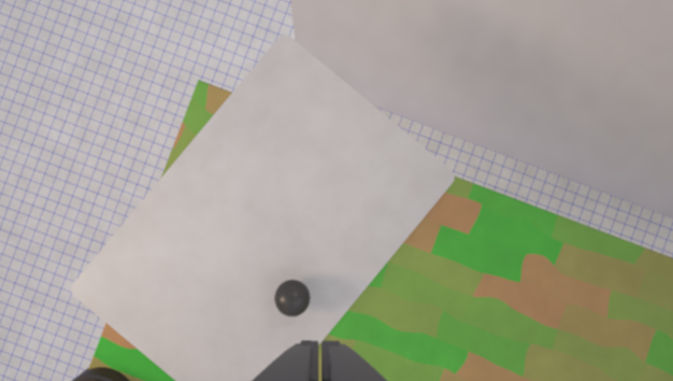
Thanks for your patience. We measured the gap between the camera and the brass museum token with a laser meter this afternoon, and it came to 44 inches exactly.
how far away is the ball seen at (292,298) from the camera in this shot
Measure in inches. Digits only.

16.2

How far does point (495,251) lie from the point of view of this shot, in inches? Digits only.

18.7

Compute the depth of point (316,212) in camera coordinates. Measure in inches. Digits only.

17.9

